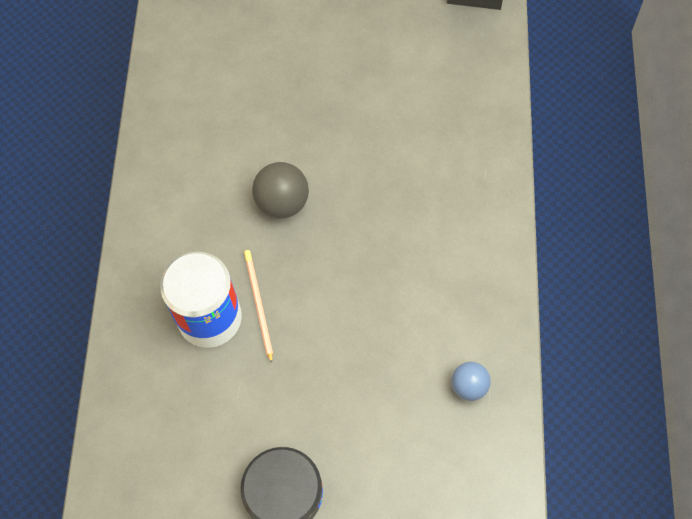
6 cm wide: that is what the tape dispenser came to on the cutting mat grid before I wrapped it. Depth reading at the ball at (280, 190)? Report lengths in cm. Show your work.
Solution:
Actual size ≈ 6.5 cm
Edge pixels: (252, 190), (308, 190)
Apparent size = 308 − 252 = 56 px
Focal length ≈ 1020 px
Depth = focal length × actual size ÷ apparent size = 1020 × 6.5 ÷ 56 = 118.4 cm
